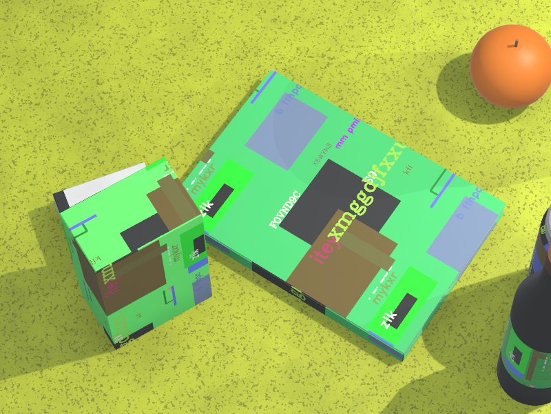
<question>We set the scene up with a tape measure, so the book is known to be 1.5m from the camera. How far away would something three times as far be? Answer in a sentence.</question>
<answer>That would be 4.5m.</answer>
